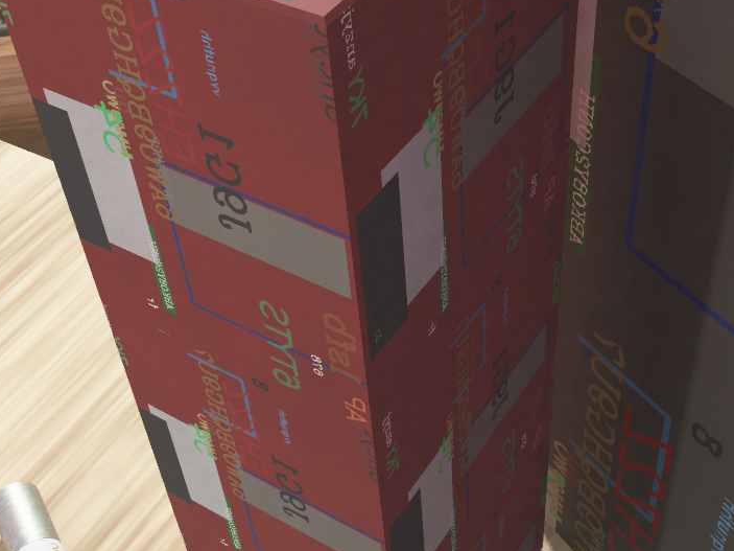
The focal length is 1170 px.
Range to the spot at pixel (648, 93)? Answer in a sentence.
I'd estimate 20 cm.

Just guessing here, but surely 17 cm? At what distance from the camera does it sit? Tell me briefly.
20 cm from the camera.

